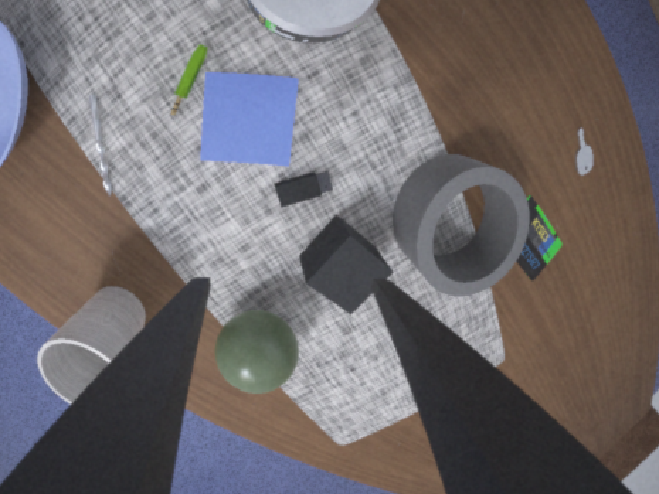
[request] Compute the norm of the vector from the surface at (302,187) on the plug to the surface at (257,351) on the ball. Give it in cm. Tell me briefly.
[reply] My estimate is 11.8 cm.
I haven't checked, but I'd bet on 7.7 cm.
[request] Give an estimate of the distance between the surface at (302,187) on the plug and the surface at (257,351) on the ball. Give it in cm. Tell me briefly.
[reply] 11.8 cm
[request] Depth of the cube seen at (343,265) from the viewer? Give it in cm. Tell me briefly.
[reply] Roughly 23 cm.
